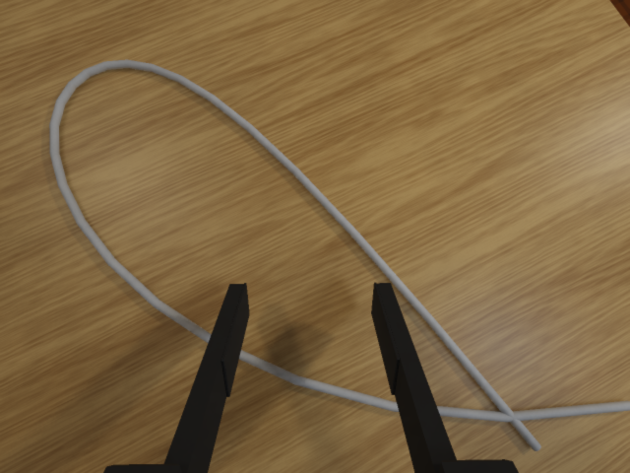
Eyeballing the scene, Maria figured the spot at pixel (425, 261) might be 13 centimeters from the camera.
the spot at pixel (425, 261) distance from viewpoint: 17.1 centimeters
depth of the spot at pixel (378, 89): 18.7 centimeters
